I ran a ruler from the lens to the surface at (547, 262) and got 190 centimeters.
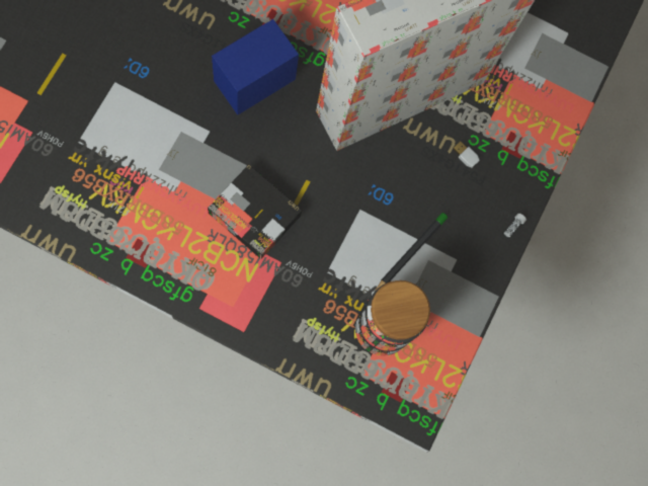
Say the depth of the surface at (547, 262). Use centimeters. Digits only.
190
